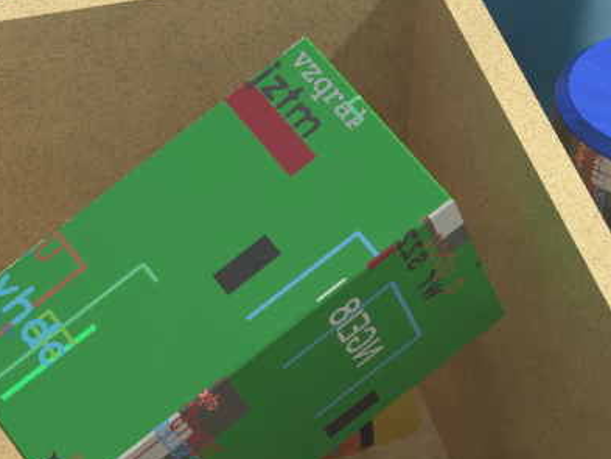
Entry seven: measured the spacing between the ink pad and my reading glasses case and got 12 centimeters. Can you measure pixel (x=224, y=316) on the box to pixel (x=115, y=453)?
About 5 centimeters
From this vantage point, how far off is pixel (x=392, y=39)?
About 89 centimeters
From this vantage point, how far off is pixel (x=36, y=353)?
About 72 centimeters
